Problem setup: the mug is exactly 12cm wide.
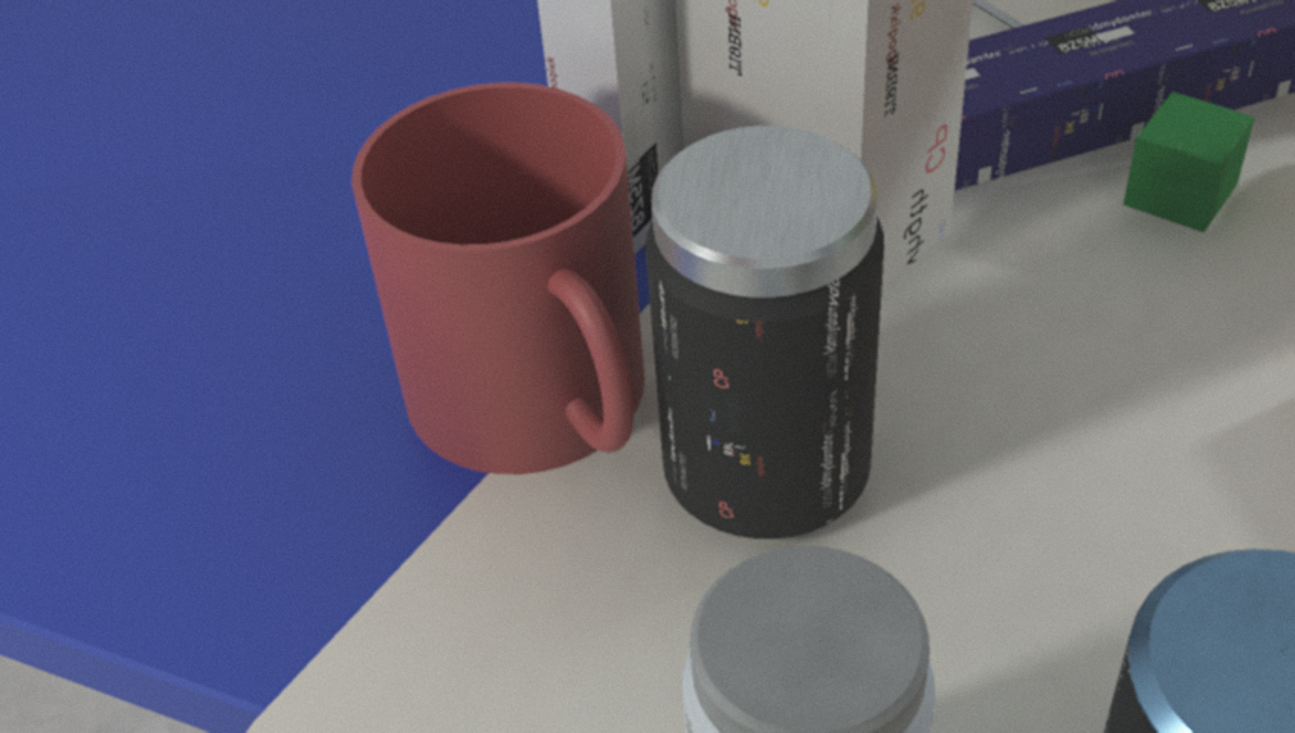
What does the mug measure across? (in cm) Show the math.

Actual size = 12.0 cm (given)
There's nothing to calculate: the width is 12.0 cm.
